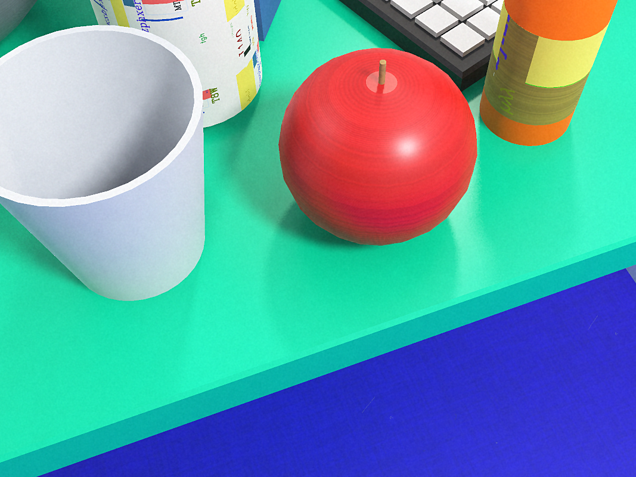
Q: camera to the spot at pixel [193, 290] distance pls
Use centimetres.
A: About 31.4 centimeters.
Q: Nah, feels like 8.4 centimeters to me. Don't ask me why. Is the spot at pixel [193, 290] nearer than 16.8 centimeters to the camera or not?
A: No.
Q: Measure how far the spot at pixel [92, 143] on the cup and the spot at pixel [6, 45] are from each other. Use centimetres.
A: About 13.1 centimeters.
